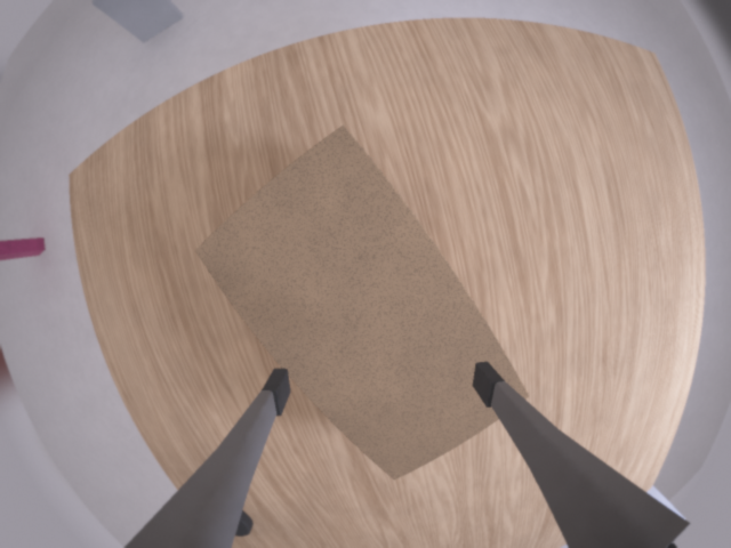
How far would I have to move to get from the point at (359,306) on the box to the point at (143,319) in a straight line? 0.289 meters
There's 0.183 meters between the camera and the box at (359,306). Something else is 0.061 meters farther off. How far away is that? 0.244 meters
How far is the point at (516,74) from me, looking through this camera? 0.234 meters
